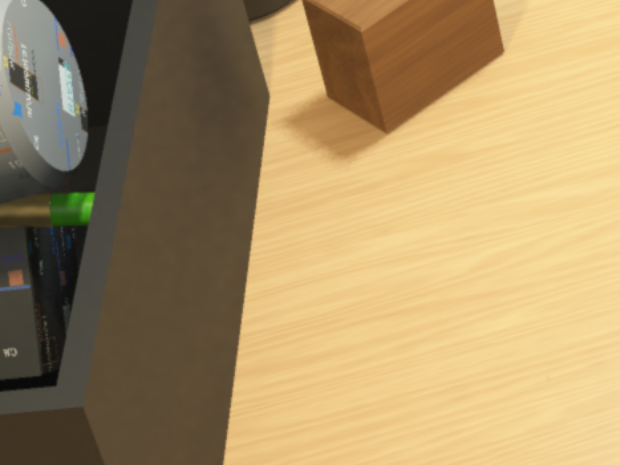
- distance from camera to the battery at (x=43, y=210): 1127 millimetres
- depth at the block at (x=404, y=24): 1266 millimetres
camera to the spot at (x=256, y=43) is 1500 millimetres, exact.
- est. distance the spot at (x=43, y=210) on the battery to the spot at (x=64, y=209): 10 millimetres
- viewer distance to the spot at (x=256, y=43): 1500 millimetres
